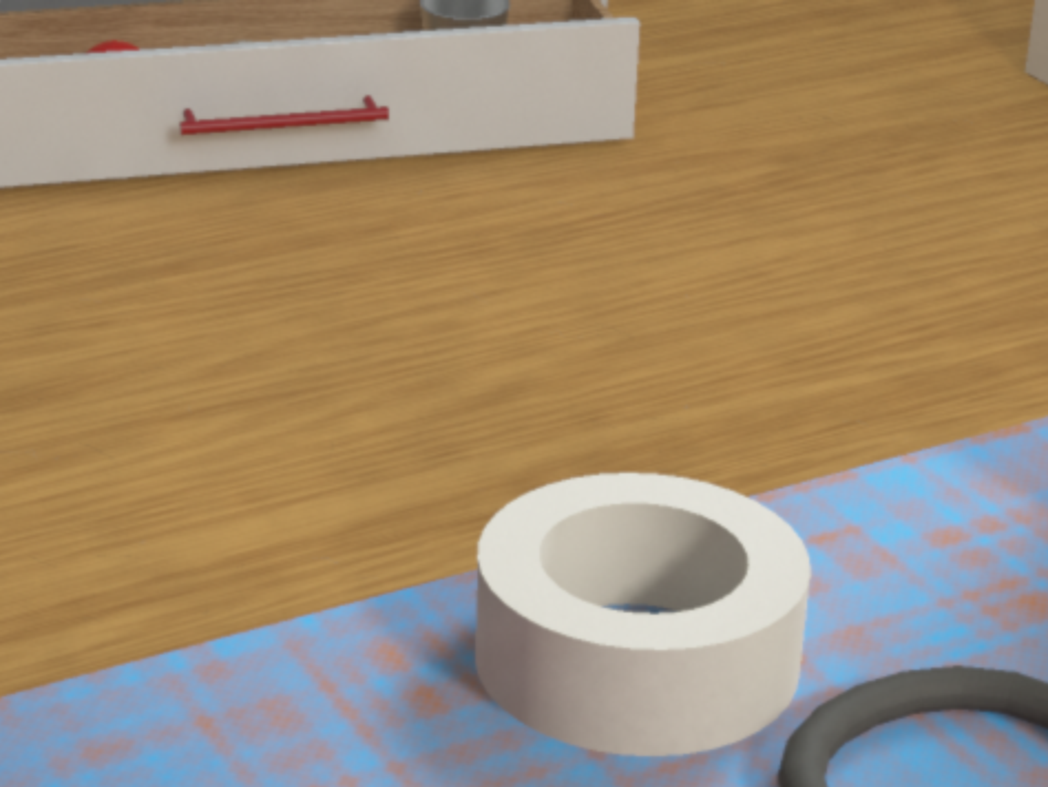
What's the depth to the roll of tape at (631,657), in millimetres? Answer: 372 millimeters.
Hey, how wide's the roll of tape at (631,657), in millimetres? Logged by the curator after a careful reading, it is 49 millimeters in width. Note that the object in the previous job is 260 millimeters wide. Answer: 49 millimeters.
